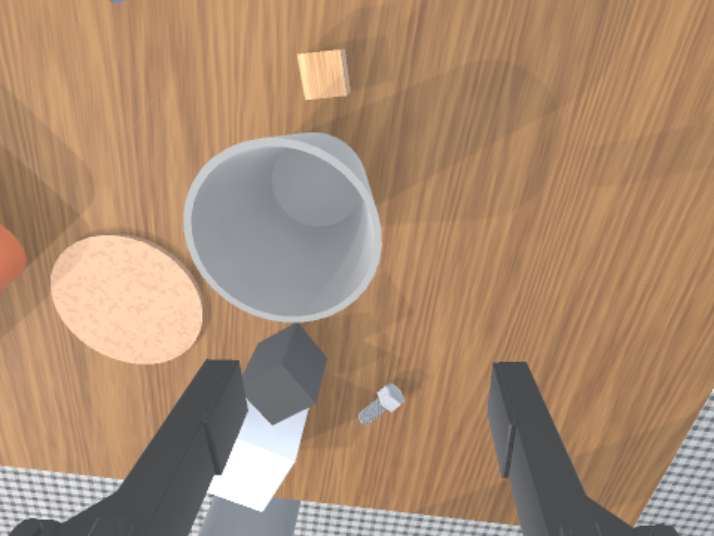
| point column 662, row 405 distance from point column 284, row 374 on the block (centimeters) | 25.6 |
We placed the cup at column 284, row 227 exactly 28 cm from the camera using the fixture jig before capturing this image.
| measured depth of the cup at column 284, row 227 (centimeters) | 28 |
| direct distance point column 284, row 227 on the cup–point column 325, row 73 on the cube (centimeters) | 8.9 |
